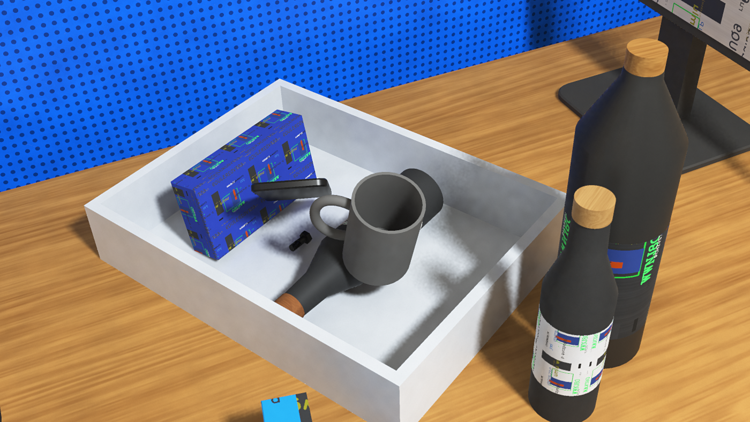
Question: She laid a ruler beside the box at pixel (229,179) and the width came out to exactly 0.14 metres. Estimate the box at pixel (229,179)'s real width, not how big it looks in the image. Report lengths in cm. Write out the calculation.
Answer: Actual span: about 14.0 cm (given)
Answer: 14.0 cm
